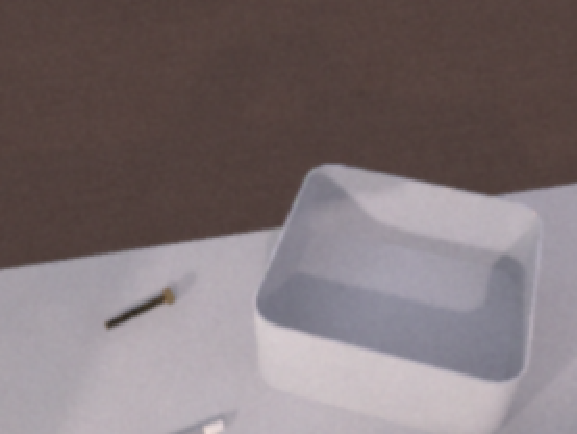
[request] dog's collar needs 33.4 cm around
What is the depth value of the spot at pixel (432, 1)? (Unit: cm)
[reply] 224.8 cm
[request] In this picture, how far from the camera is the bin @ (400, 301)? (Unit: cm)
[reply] 53.1 cm
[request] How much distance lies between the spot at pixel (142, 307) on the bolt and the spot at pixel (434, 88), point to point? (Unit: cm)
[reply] 155.6 cm
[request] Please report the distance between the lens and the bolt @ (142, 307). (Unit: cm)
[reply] 52.3 cm
